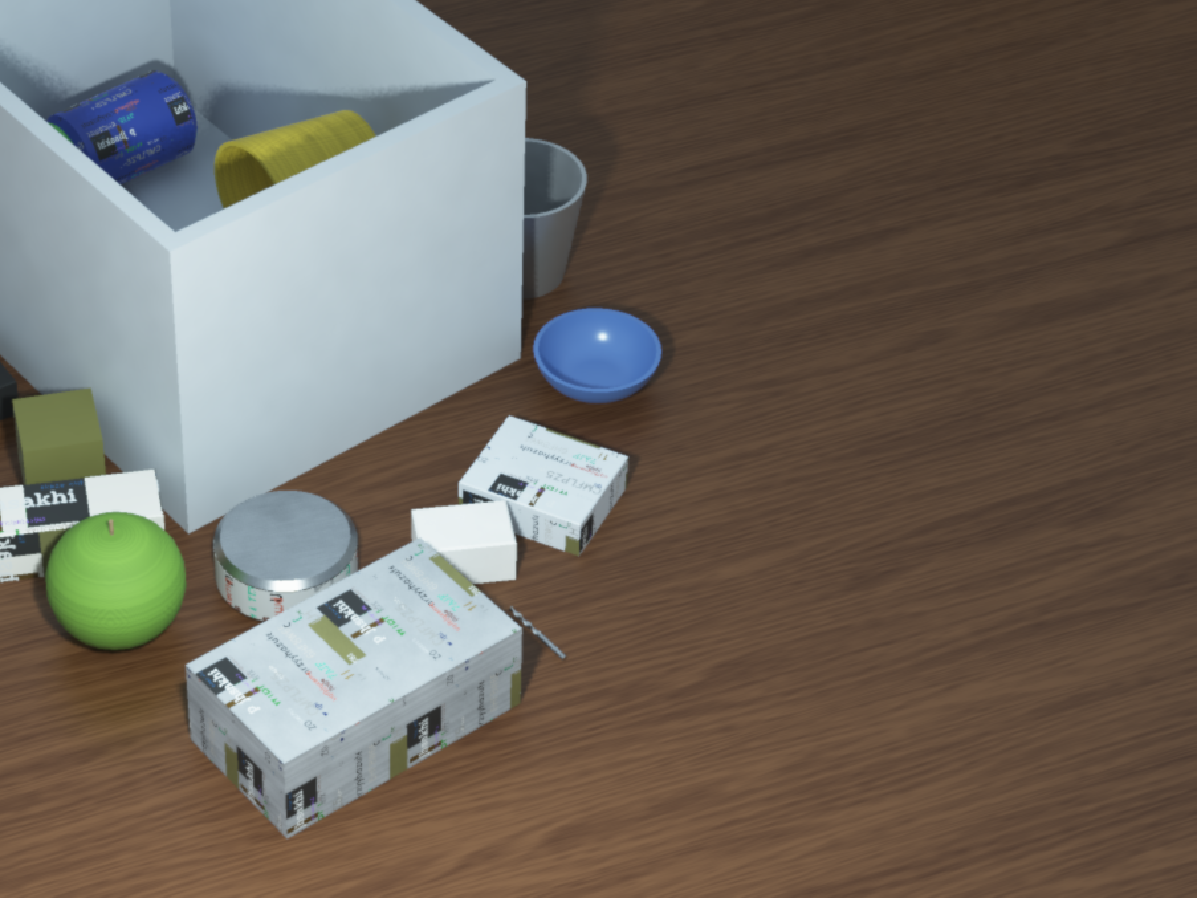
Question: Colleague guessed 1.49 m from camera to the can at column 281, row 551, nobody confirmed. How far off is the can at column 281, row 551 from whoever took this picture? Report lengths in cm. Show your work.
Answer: True size ≈ 8.8 cm
Edges: (217, 581), (345, 512)
Apparent size = √((345 − 217)² + (581 − 512)²) = 145 px
Focal length ≈ 3390 px
Depth = focal length × true size ÷ apparent size = 3390 × 8.8 ÷ 145 = 205.7 cm
